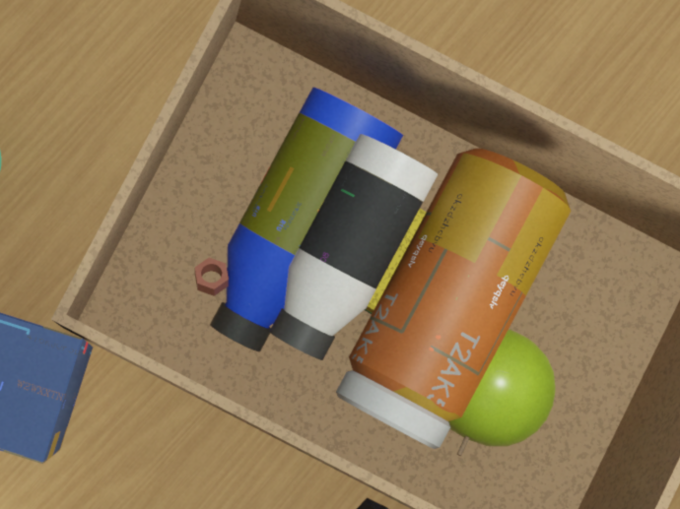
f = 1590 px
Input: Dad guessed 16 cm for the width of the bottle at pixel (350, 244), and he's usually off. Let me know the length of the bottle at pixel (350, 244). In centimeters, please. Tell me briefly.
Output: Looks like 10.7 cm.
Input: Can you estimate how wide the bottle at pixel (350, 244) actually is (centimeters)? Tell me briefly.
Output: 4.2 cm or so.
